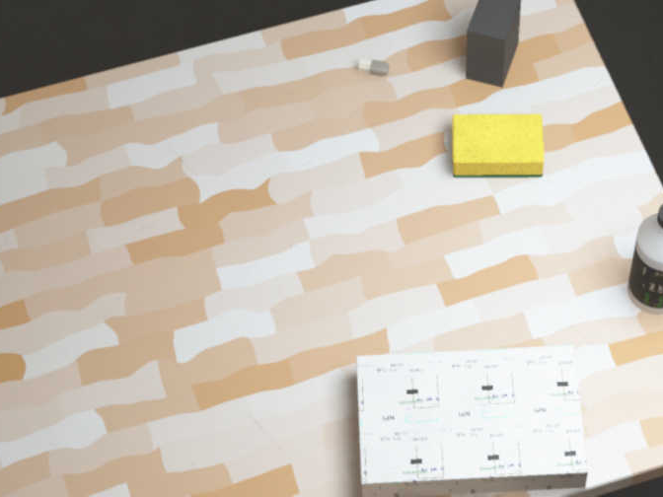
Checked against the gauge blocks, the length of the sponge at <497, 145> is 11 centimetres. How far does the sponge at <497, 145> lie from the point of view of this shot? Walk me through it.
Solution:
Actual size = 11.0 cm (as stated)
Endpoints: (453, 146), (543, 145)
Size in pixels = √((543 - 453)² + (146 - 145)²) = 90 px
Focal length ≈ 1750 px
Distance from the camera = focal length · actual size / size in pixels = 1750 · 11.0 / 90 = 213.9 cm
